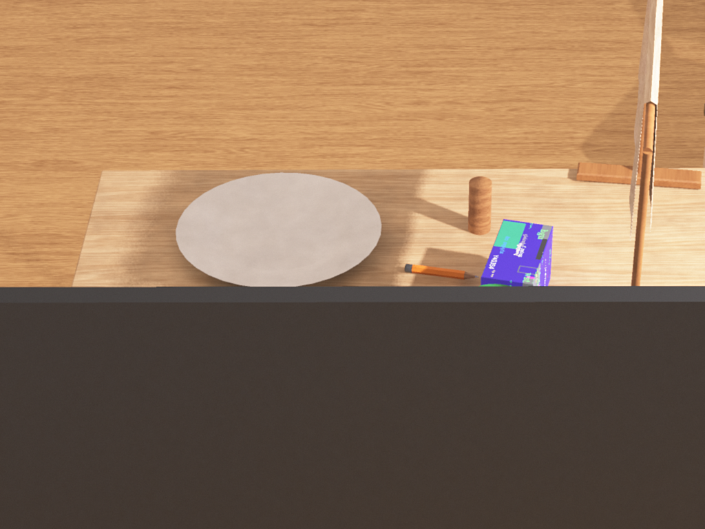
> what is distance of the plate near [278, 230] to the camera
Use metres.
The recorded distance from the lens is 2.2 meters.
2.2 meters
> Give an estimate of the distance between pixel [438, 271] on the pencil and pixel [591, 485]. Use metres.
0.74 meters
